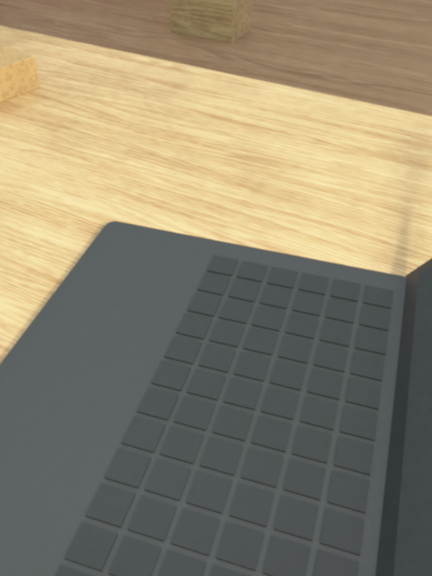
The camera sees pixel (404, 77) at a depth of 2.2 meters.
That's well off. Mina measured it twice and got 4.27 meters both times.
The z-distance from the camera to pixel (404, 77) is 4.27 meters.
